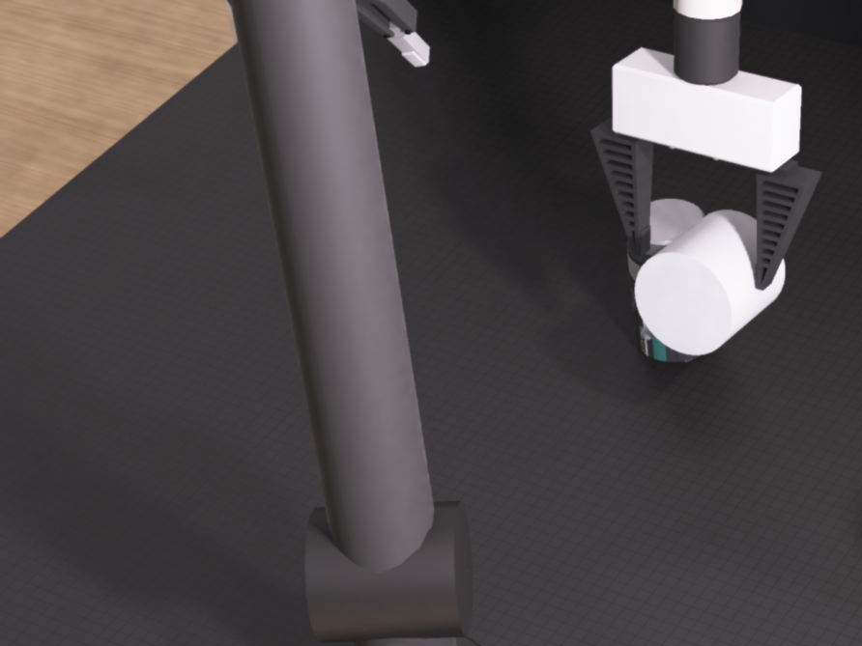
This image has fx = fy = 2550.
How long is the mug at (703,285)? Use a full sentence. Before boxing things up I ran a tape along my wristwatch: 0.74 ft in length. The span of the mug at (703,285) along its longest direction is 0.3 ft.
